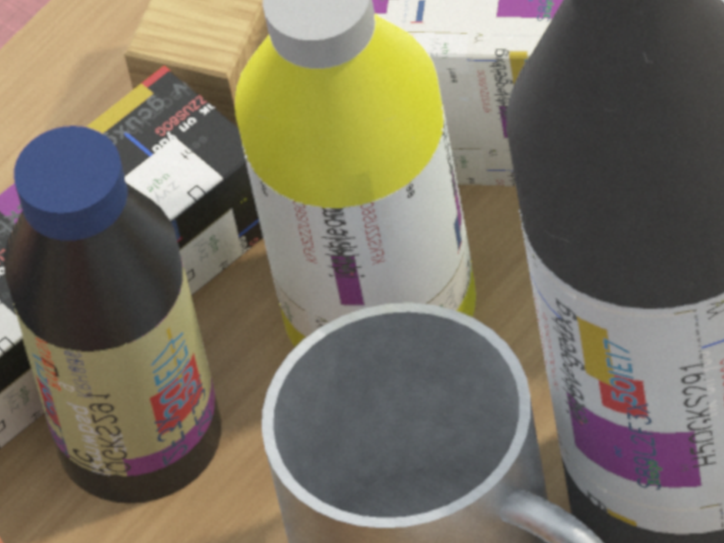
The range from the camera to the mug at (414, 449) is 1.71 meters.
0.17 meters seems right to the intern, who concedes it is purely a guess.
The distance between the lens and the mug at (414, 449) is 1.71 meters.
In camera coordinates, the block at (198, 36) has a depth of 1.79 meters.
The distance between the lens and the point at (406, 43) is 1.67 meters.
